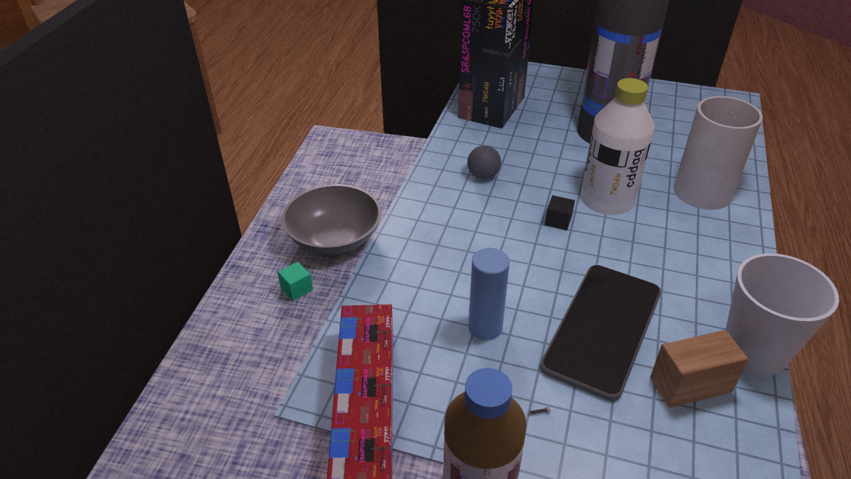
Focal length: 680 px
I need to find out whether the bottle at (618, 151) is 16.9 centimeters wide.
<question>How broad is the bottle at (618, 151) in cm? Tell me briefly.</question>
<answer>5.9 centimeters</answer>
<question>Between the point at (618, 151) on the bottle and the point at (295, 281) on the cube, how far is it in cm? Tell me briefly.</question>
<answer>Estimated: 35.3 centimeters.</answer>
